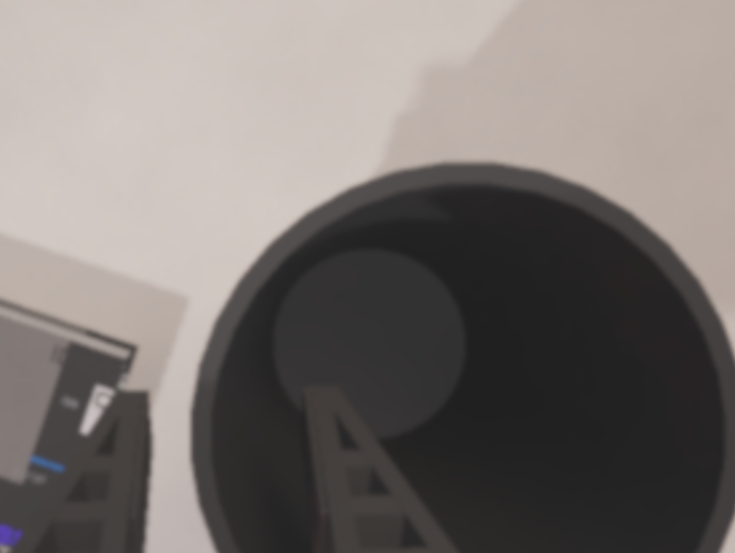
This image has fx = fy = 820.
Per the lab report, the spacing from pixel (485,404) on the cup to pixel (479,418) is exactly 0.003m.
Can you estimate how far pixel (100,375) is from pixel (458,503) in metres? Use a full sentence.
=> A string stretched from pixel (458,503) to pixel (100,375) would measure 0.074m.
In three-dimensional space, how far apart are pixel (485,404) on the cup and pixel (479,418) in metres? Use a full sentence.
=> Pixel (485,404) on the cup and pixel (479,418) are 0.003m apart.
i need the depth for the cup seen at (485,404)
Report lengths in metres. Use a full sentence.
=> The cup seen at (485,404) sits 0.174m from the camera.
